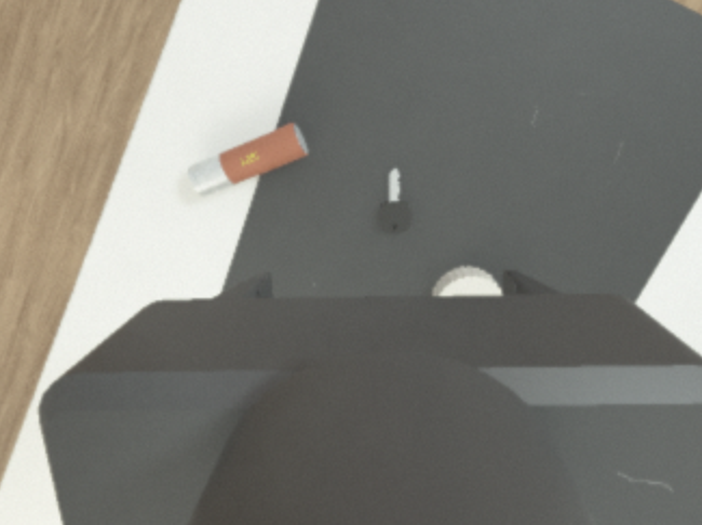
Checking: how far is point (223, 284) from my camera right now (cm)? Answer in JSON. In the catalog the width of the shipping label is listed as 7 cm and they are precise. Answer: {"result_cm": 33}
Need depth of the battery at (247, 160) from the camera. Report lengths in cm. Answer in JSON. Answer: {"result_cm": 27}
